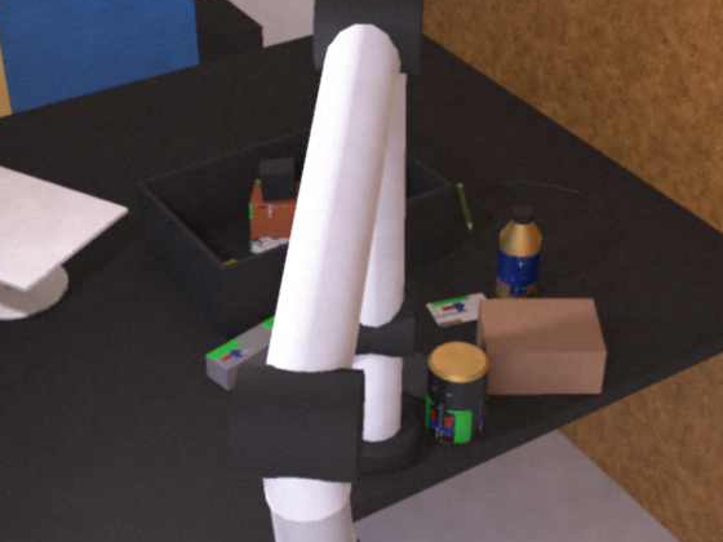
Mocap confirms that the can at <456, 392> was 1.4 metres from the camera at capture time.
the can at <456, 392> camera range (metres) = 1.4
